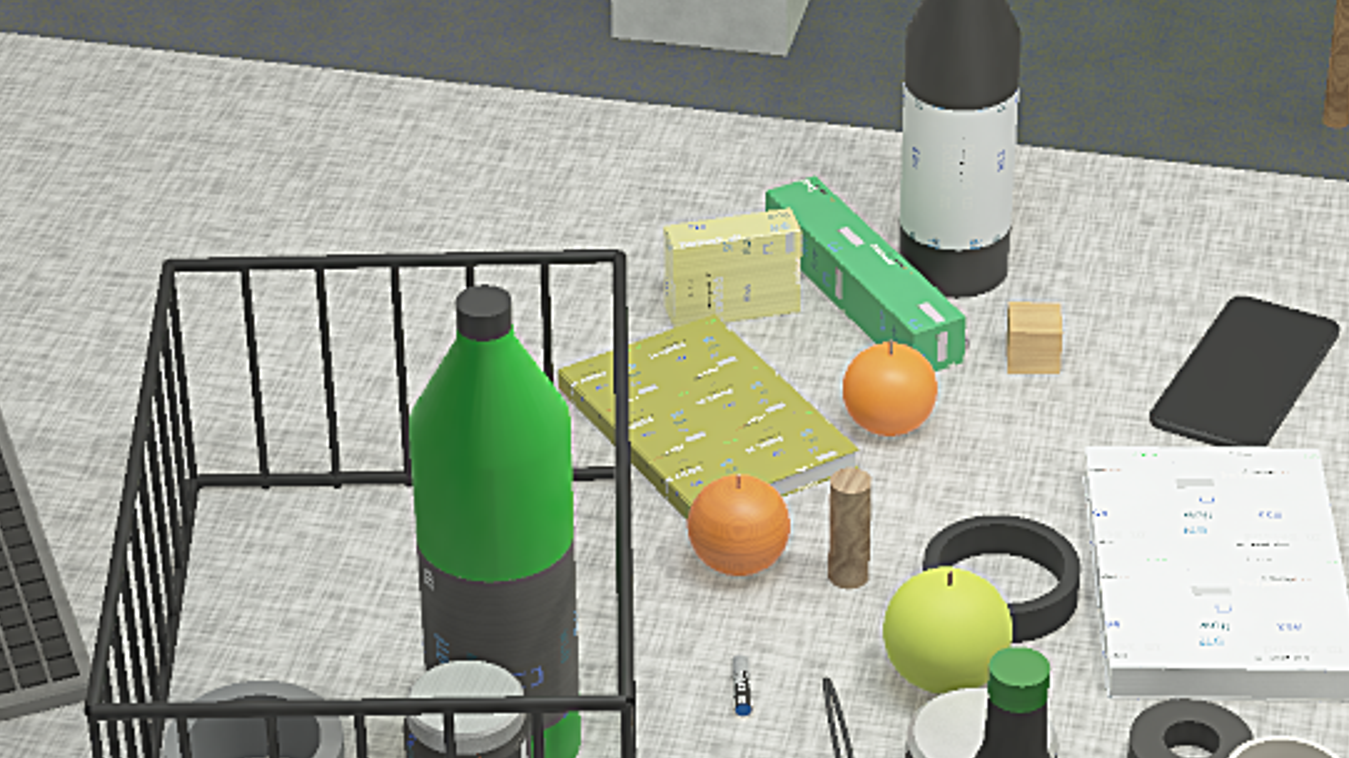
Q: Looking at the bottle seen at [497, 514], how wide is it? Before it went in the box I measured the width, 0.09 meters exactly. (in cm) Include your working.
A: Actual span = 9.0 cm (your figure)
Answer: 9.0 cm
